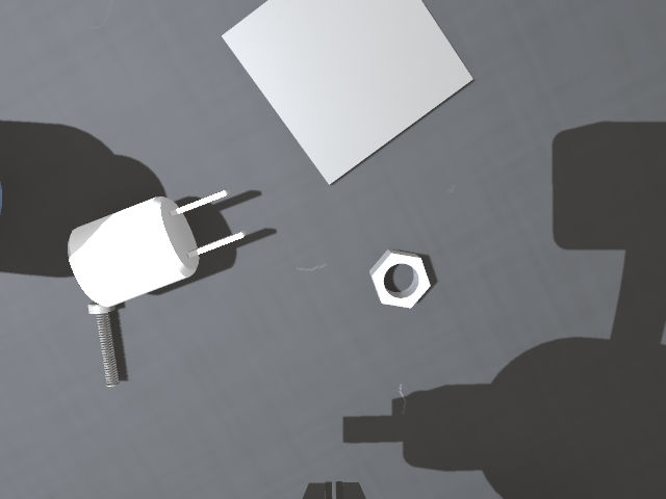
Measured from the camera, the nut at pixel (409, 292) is 167 millimetres away.
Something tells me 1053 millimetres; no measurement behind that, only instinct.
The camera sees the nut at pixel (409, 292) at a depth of 167 millimetres.
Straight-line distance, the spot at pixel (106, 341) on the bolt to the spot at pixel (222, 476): 60 millimetres.
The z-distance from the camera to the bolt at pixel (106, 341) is 166 millimetres.
